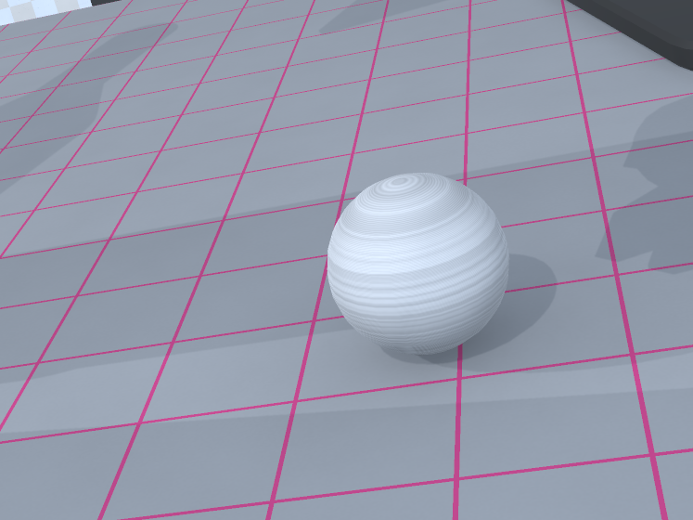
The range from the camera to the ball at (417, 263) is 0.27 metres.
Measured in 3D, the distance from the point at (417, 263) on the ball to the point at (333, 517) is 0.056 metres.
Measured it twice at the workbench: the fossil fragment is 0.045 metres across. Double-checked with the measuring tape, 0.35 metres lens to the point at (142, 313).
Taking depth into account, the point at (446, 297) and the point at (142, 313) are 0.106 metres apart.
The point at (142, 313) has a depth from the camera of 0.35 metres.
